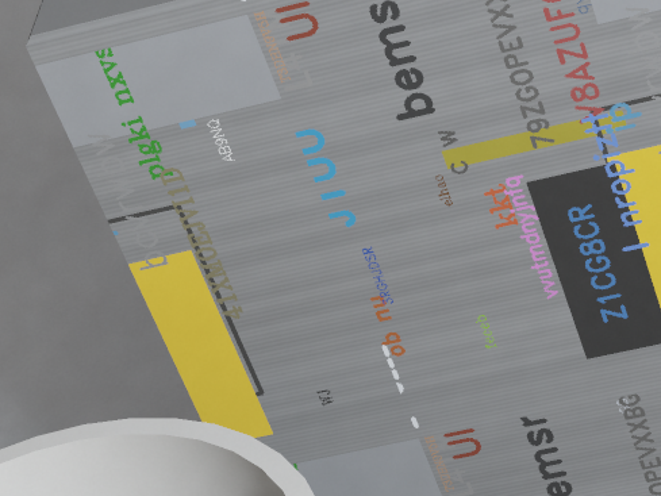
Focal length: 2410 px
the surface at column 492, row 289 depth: 312 millimetres
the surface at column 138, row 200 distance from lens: 308 millimetres
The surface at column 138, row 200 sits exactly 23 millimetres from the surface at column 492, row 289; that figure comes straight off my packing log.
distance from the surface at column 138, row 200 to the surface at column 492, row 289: 23 millimetres
